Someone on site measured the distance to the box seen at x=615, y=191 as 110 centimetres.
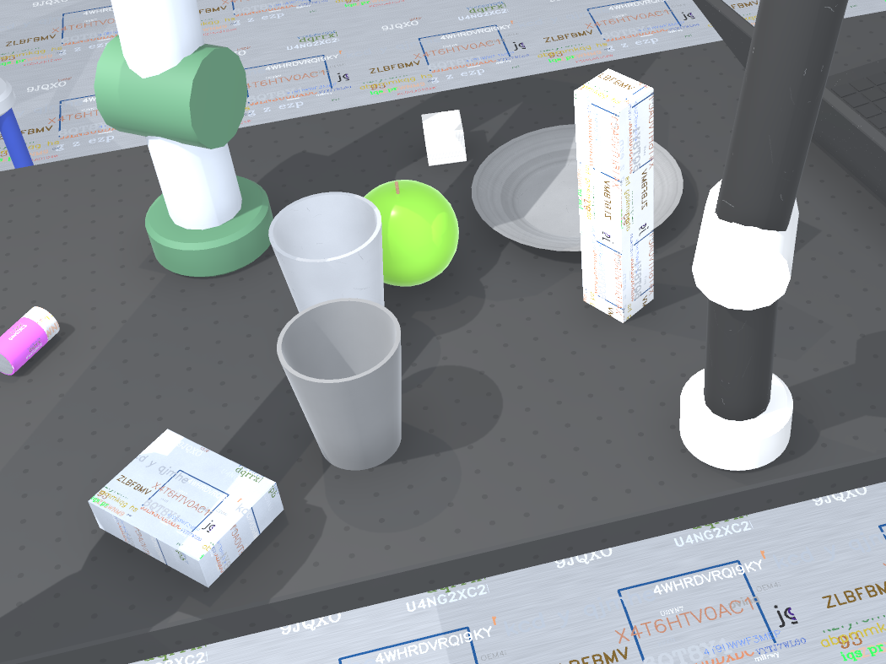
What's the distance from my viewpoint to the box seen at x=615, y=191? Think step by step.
Distance from the camera: about 110.0 cm (as stated)
No estimate is needed, so the answer is 110.0 cm.
